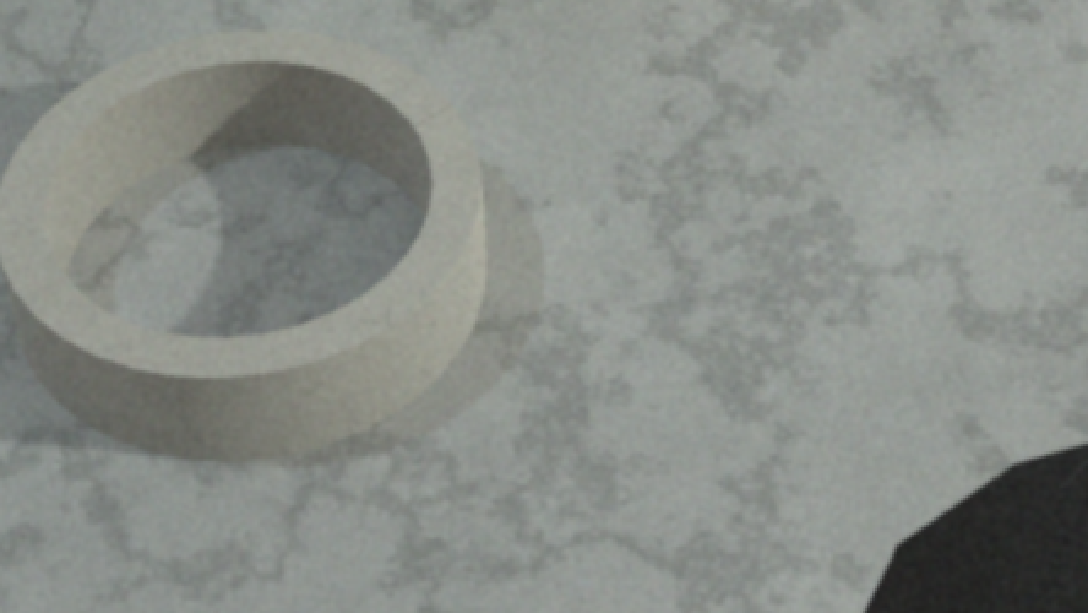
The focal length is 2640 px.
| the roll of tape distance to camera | 48.3 centimetres |
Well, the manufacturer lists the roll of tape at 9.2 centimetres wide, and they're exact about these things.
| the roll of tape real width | 9.2 centimetres |
